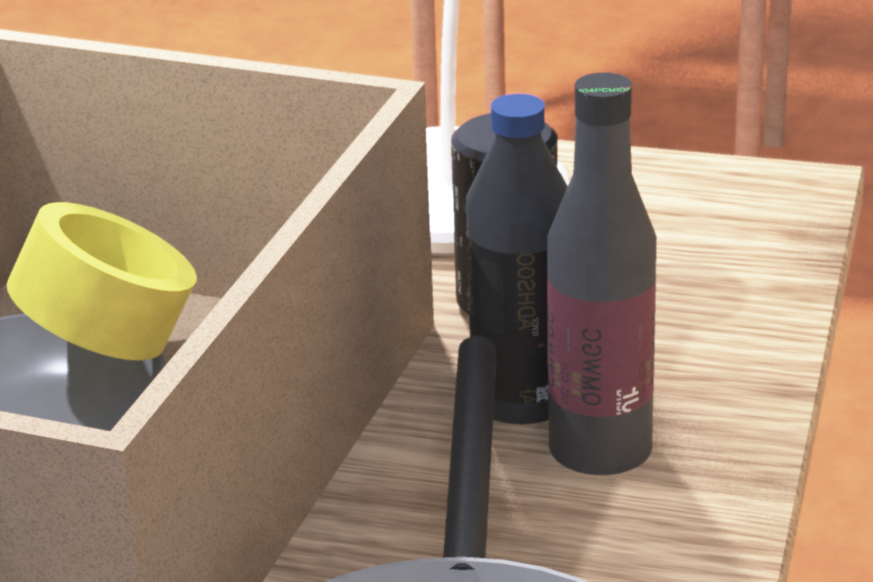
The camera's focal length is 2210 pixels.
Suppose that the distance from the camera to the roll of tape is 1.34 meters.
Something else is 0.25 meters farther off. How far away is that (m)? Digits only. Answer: 1.59
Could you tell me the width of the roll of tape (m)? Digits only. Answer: 0.1
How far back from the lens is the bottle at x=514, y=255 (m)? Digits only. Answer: 1.32
